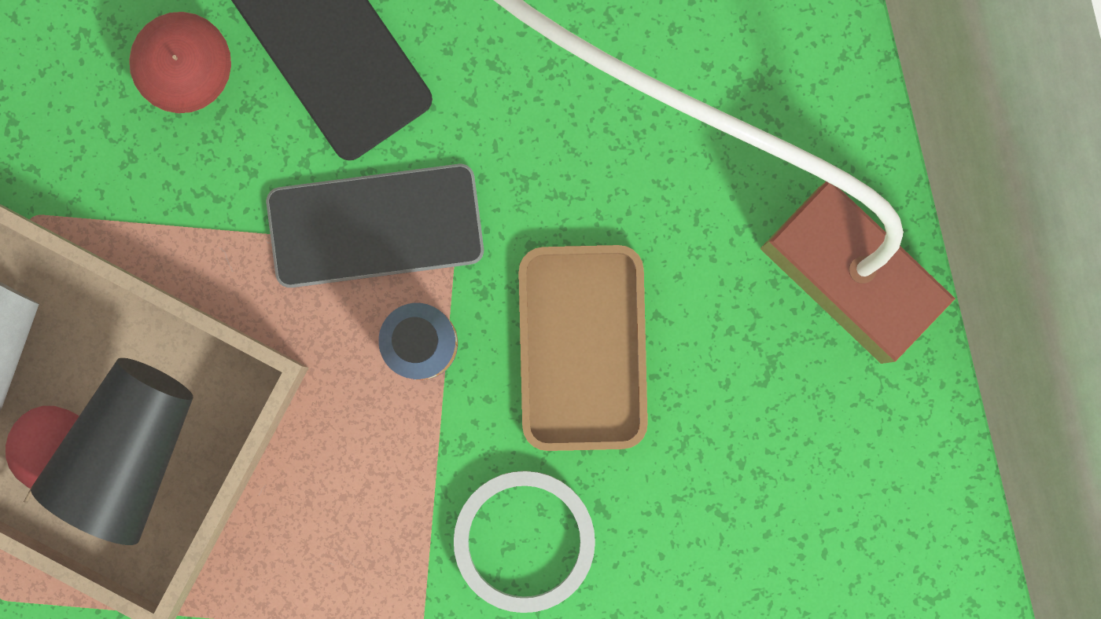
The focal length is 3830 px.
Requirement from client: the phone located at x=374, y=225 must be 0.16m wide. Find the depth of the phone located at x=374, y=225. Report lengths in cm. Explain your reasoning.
Physical size ~ 6.9 cm
Endpoints: (368, 176), (381, 276)
Size in the image = sqrt((381 - 368)**2 + (276 - 176)**2) = 101 px
Distance = focal length * physical size / size in the image = 3830 * 6.9 / 101 = 261.7 cm
